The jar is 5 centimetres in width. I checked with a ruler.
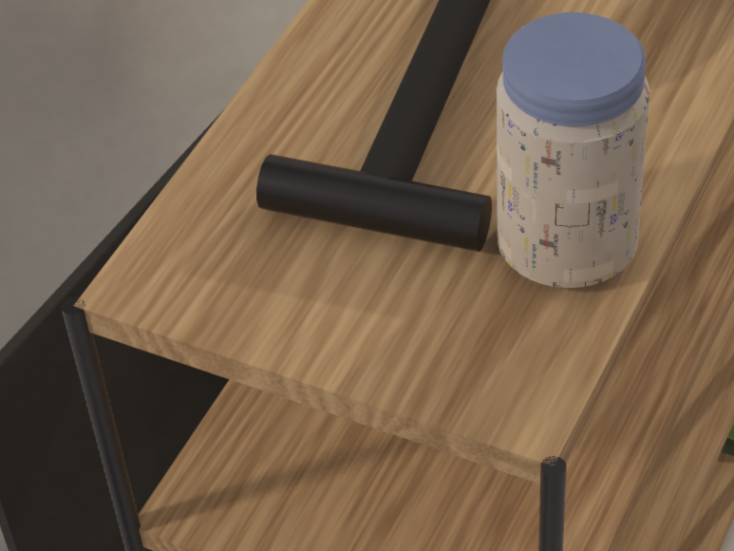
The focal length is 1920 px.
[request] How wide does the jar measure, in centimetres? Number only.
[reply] 5
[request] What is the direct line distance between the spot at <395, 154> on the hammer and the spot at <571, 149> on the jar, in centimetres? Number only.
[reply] 10
